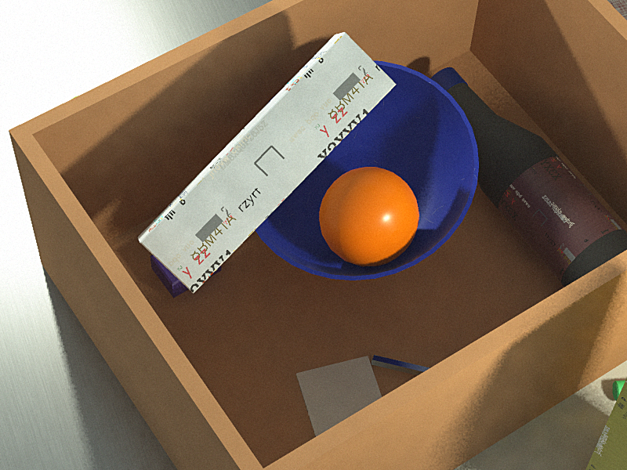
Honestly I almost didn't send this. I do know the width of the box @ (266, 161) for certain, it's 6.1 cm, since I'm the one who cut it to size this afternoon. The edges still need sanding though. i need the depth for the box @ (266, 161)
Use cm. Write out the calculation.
Actual span = 6.1 cm, as given
Opposite edges: (238, 134), (295, 188)
Apparent span = sqrt((295 - 238)^2 + (188 - 134)^2) = 79 px
Focal length: about 1530 px
Distance = focal length * actual span / apparent span = 1530 * 6.1 / 79 = 118.1 cm
